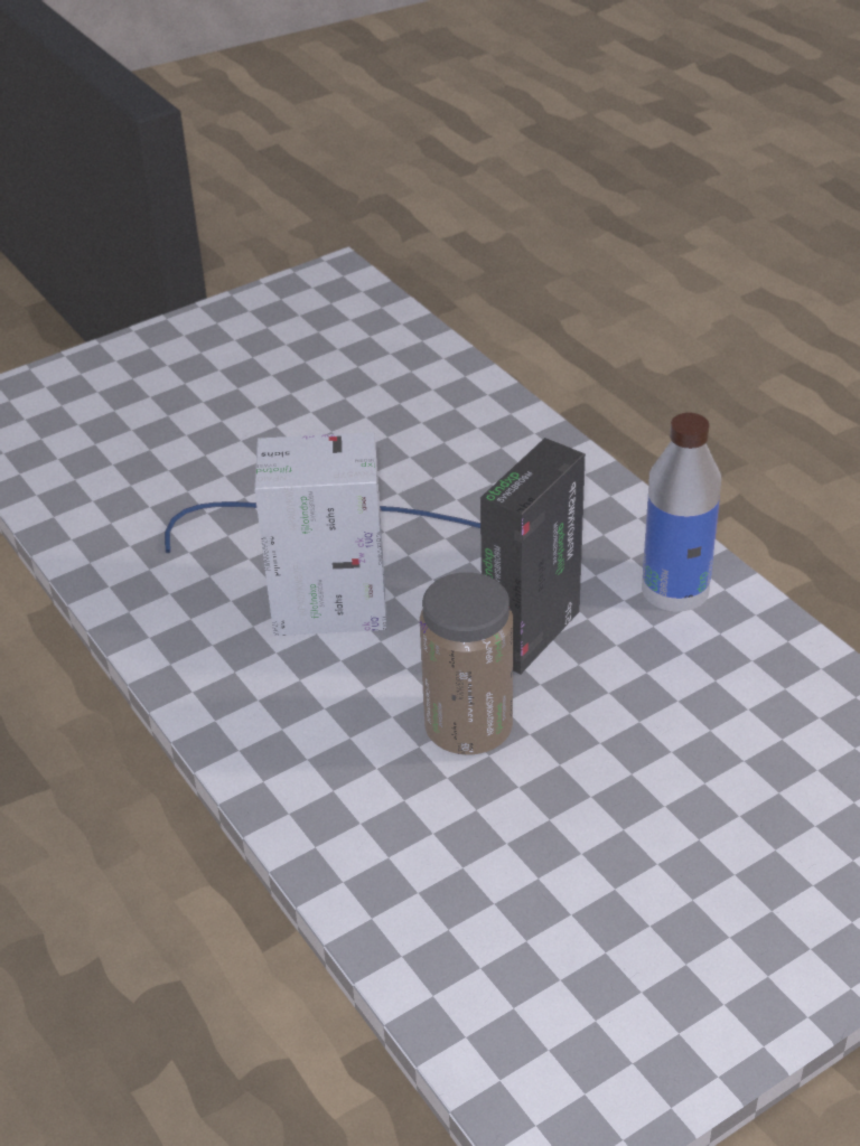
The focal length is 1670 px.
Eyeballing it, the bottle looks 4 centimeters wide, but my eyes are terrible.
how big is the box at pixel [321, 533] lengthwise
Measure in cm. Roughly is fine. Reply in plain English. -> I'd put the box at pixel [321, 533] at 17 centimeters.
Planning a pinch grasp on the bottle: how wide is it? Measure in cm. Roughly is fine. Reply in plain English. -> The bottle: about 6 centimeters.
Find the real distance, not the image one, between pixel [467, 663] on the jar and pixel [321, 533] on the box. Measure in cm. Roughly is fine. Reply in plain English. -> They're about 18 centimeters apart.
